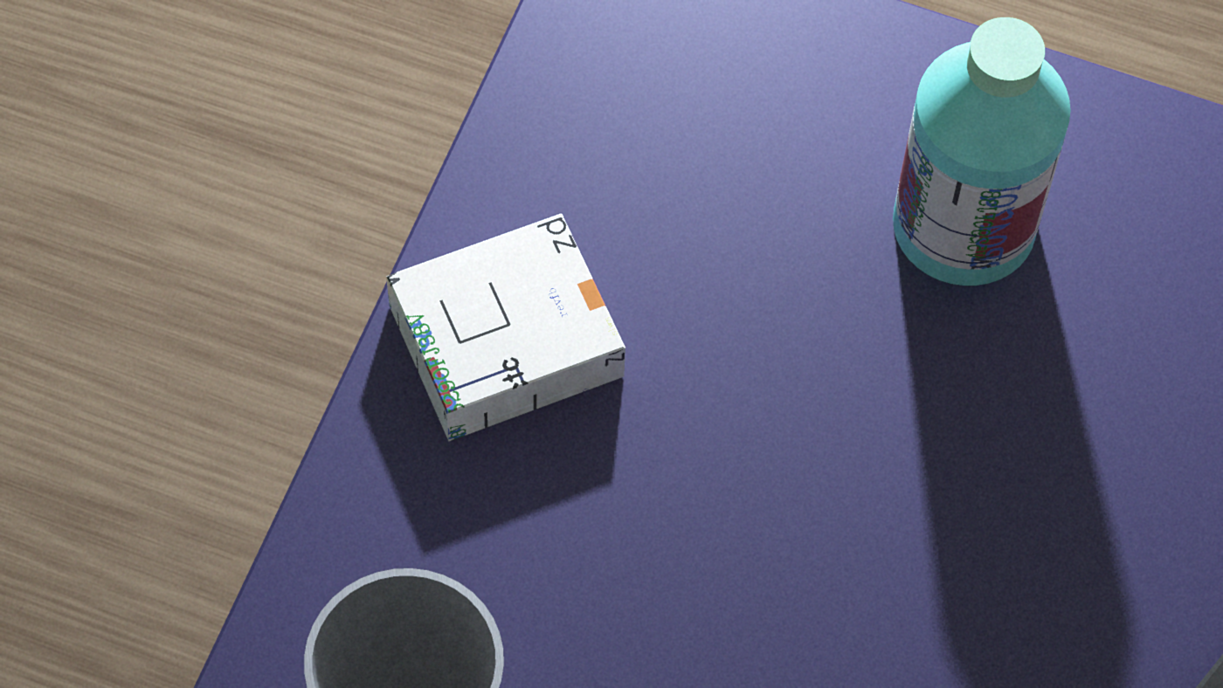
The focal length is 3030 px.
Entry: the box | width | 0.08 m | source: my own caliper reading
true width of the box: 0.08 m
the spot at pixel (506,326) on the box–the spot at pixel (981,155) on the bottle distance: 0.2 m
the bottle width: 0.06 m
